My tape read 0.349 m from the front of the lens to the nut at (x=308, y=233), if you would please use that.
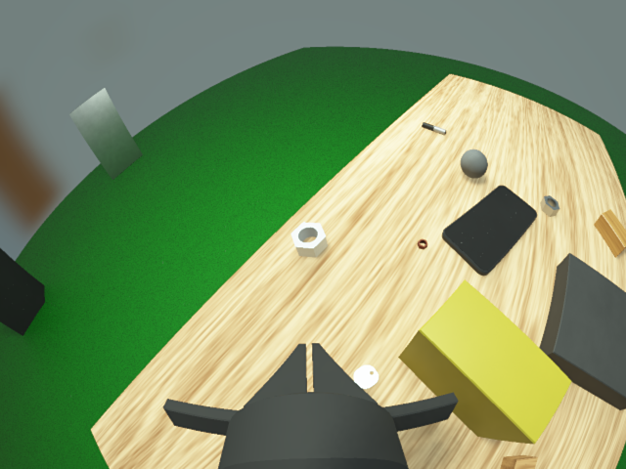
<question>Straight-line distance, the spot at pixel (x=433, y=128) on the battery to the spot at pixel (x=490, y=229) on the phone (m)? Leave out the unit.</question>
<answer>0.285</answer>
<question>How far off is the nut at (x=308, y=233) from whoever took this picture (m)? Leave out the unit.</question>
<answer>0.349</answer>
